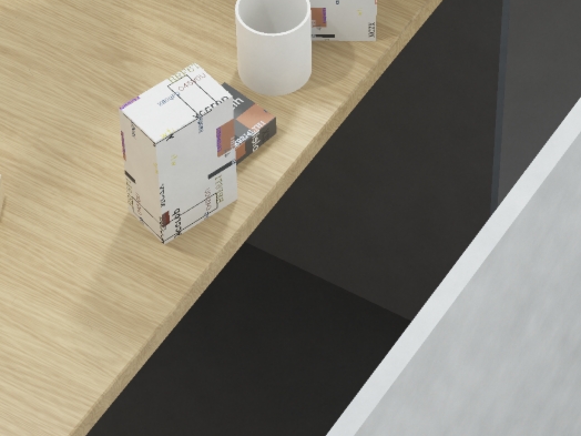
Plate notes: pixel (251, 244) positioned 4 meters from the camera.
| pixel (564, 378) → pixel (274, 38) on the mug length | 0.5 meters |
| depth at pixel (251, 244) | 4 meters |
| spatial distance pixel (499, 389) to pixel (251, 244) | 1.4 meters |
